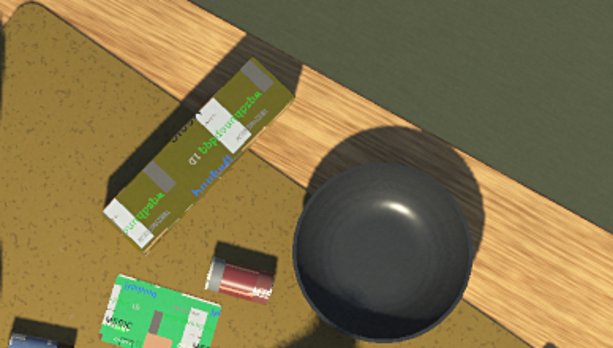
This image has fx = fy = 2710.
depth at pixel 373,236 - 2.15 m.
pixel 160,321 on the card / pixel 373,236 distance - 0.18 m.
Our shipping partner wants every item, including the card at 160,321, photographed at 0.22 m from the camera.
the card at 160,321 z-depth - 2.13 m.
